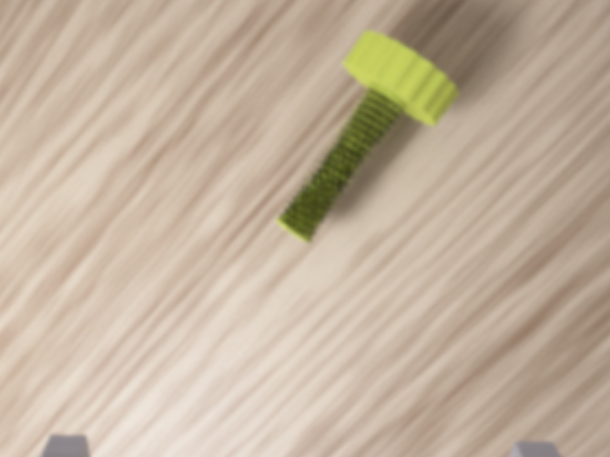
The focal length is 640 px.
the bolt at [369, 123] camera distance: 11 inches.
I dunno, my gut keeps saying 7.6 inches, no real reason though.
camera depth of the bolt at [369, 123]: 11 inches.
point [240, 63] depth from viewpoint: 12.9 inches.
